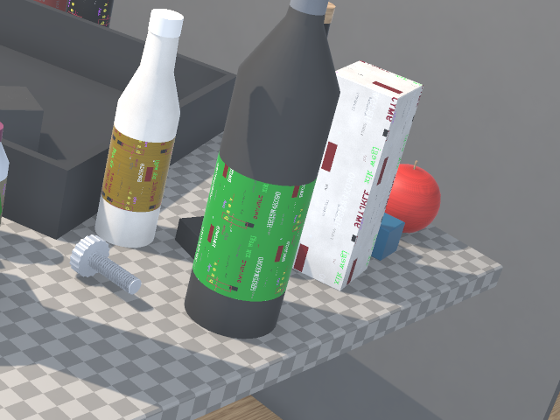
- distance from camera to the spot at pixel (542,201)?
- 154.3 centimeters from the camera.
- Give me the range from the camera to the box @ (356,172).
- 106.1 centimeters.
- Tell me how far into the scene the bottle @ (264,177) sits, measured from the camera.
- It's about 91.9 centimeters away.
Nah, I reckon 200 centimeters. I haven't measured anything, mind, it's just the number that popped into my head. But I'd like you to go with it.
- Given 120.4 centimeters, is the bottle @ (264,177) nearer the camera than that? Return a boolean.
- True
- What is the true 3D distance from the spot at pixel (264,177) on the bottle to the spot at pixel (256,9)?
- They're about 96.4 centimeters apart.
